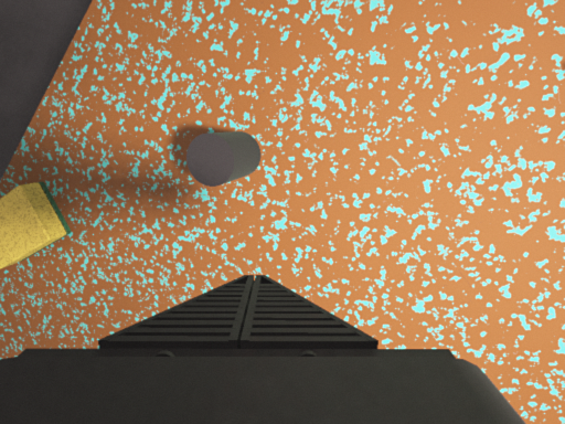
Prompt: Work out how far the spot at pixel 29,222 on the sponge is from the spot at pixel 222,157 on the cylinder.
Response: Roughly 0.278 metres.

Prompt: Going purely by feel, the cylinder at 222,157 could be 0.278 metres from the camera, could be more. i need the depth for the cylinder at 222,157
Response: Roughly 0.281 metres.

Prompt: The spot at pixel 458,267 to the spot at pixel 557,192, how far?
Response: Roughly 0.093 metres.

